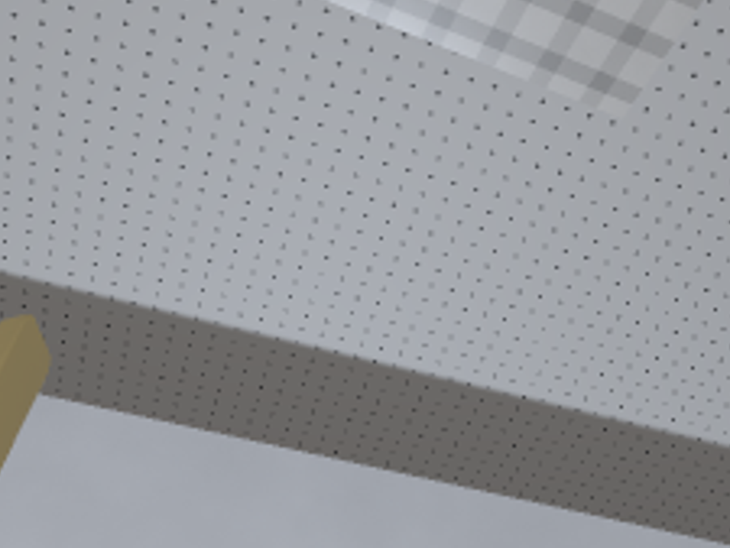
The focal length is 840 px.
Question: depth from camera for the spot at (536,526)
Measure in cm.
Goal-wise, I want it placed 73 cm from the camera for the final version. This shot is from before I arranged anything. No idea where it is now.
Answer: 63.3 cm.

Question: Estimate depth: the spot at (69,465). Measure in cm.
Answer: 57.8 cm.

